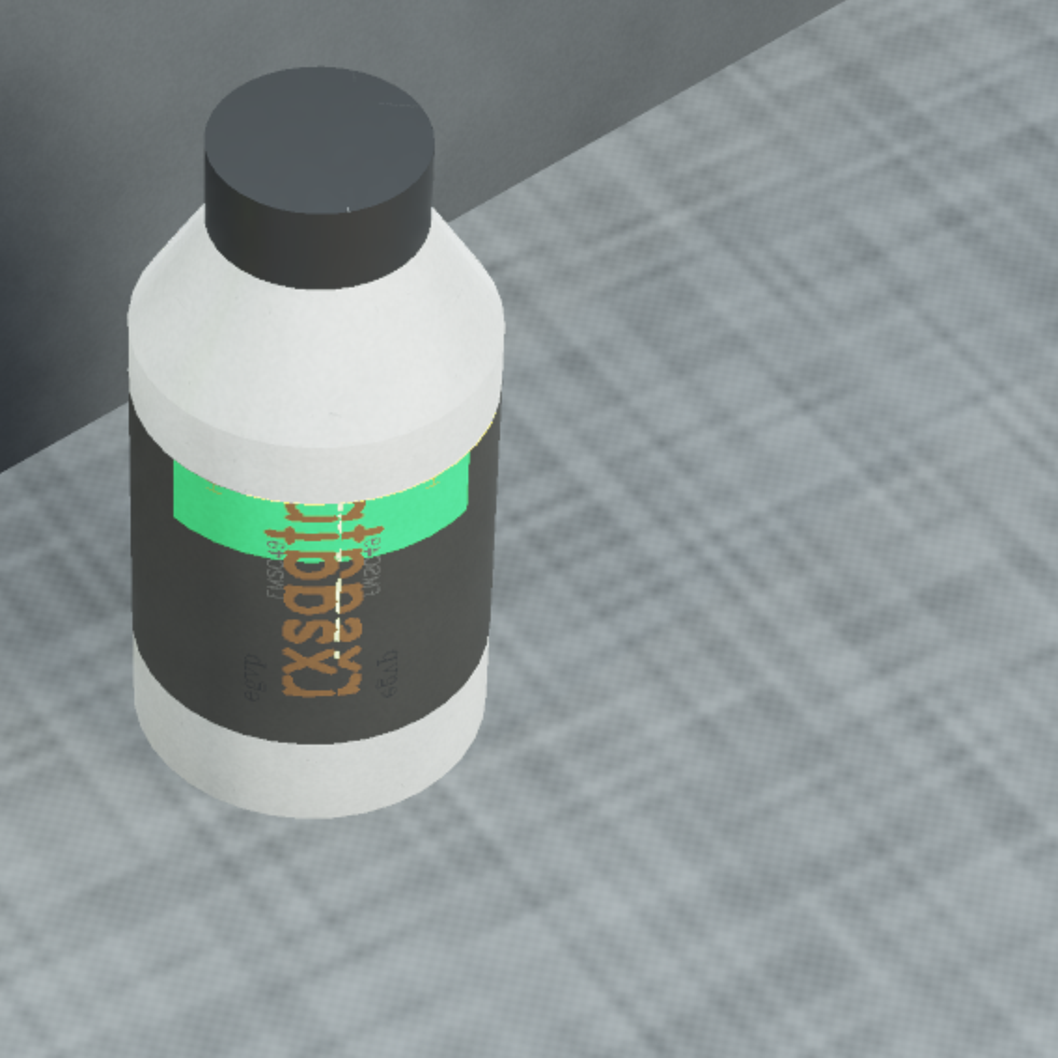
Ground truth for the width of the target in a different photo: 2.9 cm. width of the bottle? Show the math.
Distance ≈ 69.5 cm
Endpoints: (129, 443), (499, 443)
Size in pixels = 499 - 129 = 370 px
Focal length ≈ 5170 px
Physical size = distance * size in pixels / focal length = 69.5 * 370 / 5170 = 5.0 cm
